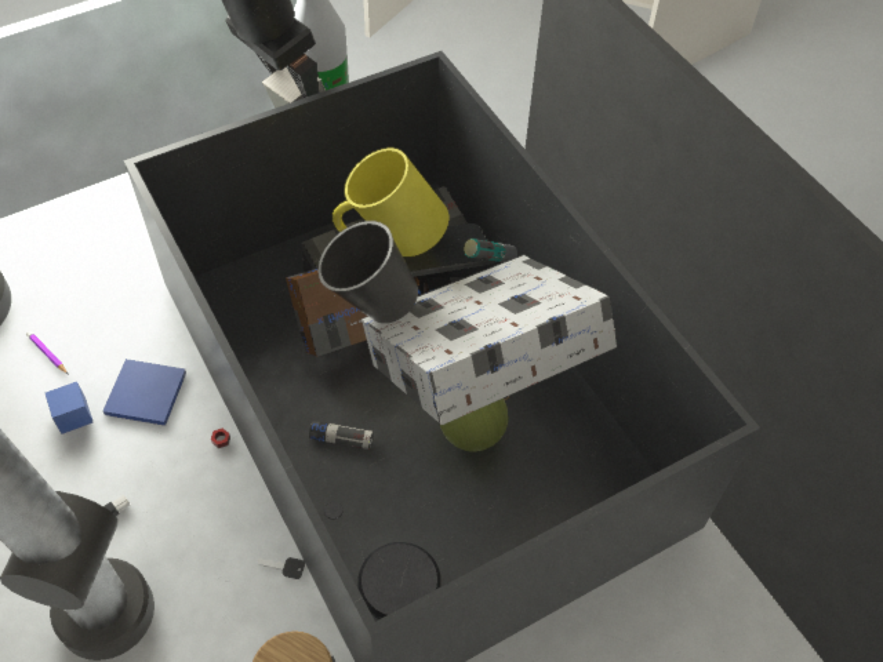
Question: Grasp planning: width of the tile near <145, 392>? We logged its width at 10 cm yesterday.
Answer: 10 cm wide.

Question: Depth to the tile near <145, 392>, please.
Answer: It's 153.6 cm away.

